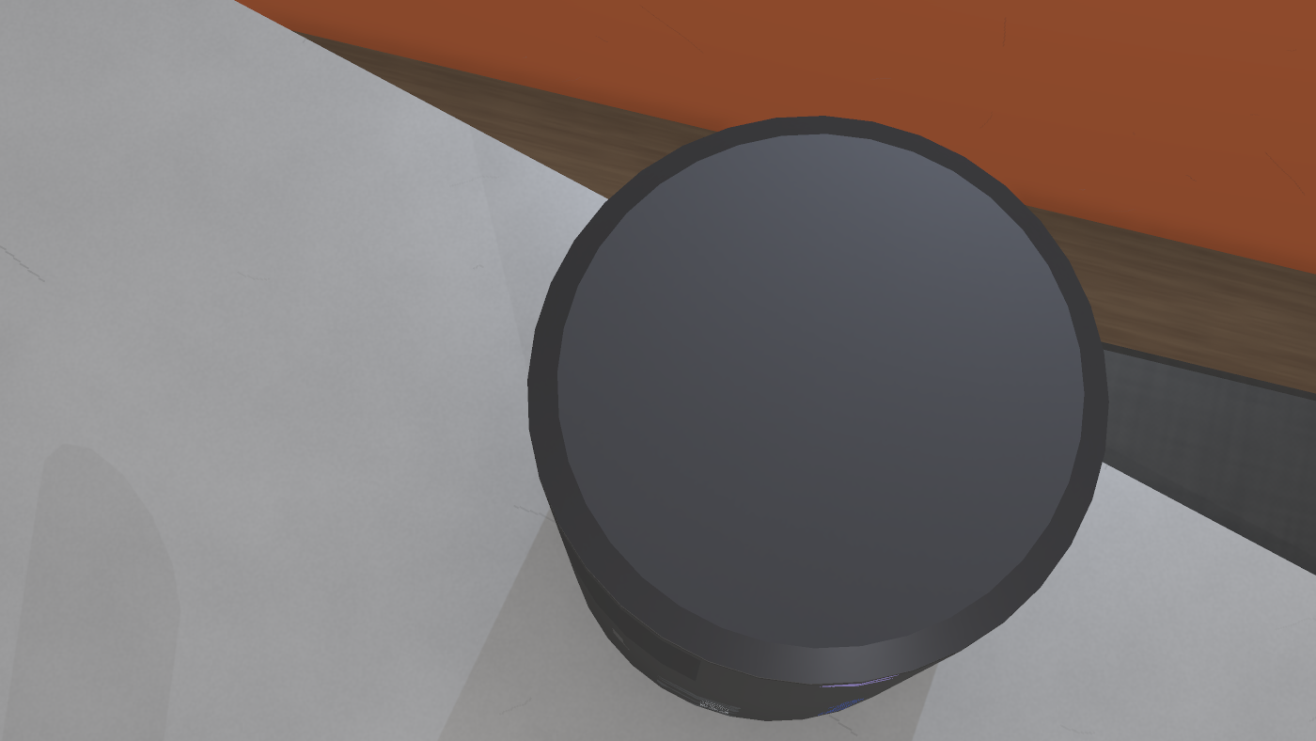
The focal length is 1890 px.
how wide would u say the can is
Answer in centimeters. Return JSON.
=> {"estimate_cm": 7.3}
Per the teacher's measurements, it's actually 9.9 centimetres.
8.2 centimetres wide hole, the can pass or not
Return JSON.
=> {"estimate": false}
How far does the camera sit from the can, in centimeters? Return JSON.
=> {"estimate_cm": 31.8}
